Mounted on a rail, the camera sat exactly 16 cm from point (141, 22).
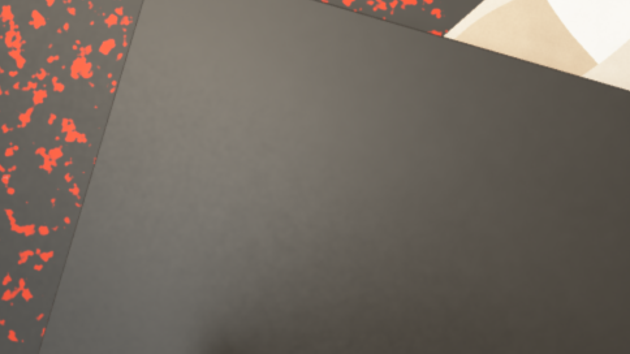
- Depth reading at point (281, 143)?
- 16 cm from the camera.
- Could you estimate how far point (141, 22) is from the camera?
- 16 cm, going by the figure you gave.
